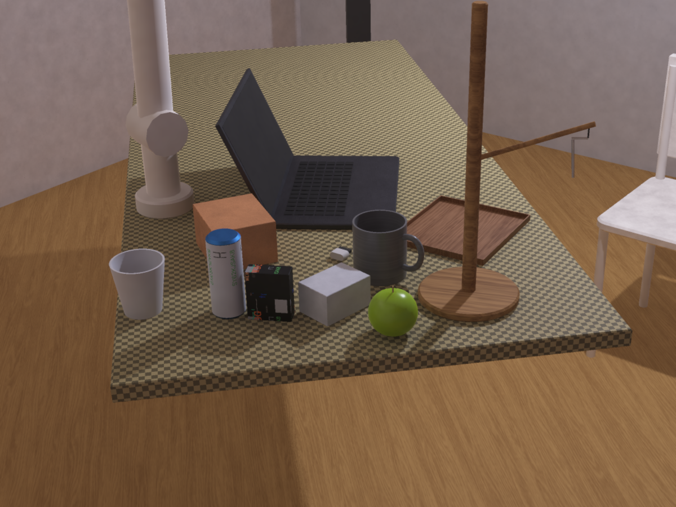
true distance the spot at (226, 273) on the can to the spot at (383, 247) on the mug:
0.26 meters
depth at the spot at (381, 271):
1.61 meters
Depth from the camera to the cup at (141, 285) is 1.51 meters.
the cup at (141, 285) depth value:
1.51 meters
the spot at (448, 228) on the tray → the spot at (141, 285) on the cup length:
0.58 meters
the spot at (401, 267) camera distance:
1.63 meters
